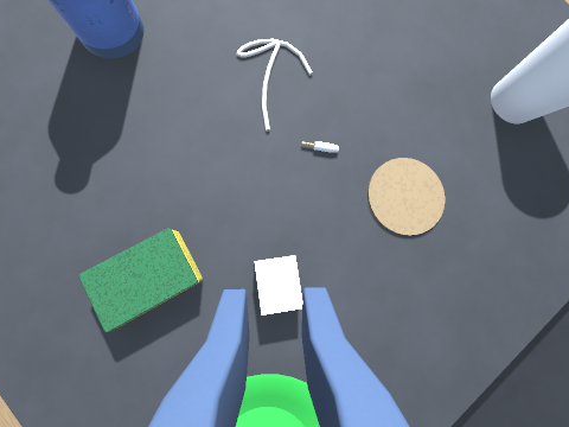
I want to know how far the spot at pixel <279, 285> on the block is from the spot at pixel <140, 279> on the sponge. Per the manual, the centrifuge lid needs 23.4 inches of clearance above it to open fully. 4.8 inches or so.
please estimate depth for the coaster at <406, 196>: About 12.8 inches from the camera.
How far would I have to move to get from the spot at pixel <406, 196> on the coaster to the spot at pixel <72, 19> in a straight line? About 14.4 inches apart.
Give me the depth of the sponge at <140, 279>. About 10 inches.
